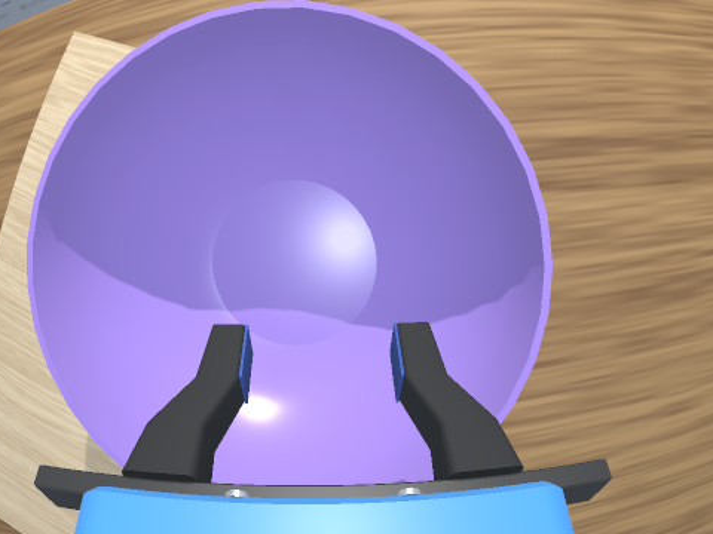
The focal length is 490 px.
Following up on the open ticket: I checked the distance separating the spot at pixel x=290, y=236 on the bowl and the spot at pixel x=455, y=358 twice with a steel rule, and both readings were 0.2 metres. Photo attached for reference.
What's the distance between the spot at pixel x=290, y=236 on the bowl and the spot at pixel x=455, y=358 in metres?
0.2 meters

